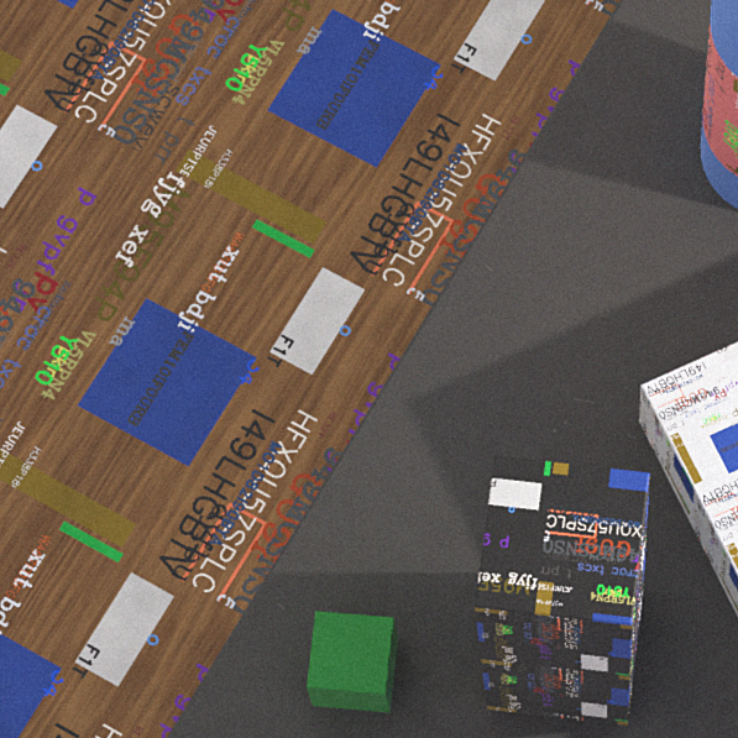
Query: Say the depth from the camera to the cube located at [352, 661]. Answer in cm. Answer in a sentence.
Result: The depth at the cube located at [352, 661] is 159 centimetres.
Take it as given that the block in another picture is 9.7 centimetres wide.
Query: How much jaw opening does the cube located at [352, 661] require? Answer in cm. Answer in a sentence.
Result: In reality, the cube located at [352, 661] is 4 centimetres wide.
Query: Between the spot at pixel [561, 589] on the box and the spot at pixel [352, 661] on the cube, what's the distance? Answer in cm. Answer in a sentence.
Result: The straight-line distance between the spot at pixel [561, 589] on the box and the spot at pixel [352, 661] on the cube is 18 centimetres.
